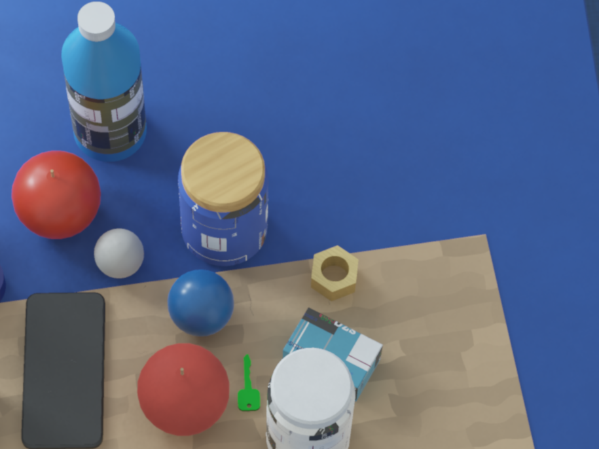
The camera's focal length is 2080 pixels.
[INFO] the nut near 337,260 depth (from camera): 5.9 feet
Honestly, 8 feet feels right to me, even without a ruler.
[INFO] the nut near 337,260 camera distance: 5.9 feet
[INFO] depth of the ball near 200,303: 5.7 feet
